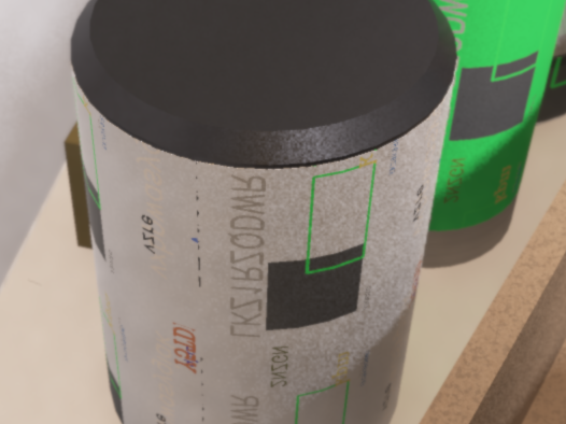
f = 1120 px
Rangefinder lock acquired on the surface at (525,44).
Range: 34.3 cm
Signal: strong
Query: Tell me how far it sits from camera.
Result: 34.3 cm.
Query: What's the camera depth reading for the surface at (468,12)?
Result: 32.8 cm.
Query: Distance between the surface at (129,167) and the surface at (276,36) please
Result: 4.7 cm.
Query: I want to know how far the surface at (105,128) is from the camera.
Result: 25.1 cm.
